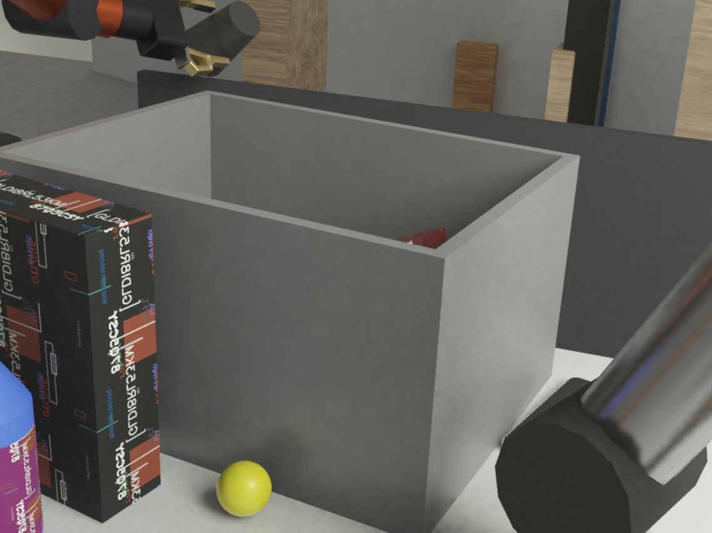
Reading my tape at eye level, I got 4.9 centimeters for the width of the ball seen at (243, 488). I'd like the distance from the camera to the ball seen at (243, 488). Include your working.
Real span = 4.9 cm (given)
Endpoints: (216, 488), (271, 488)
Apparent span = 271 - 216 = 55 px
Focal length ≈ 1010 px
Depth = focal length × real span / apparent span = 1010 × 4.9 / 55 = 90.0 cm
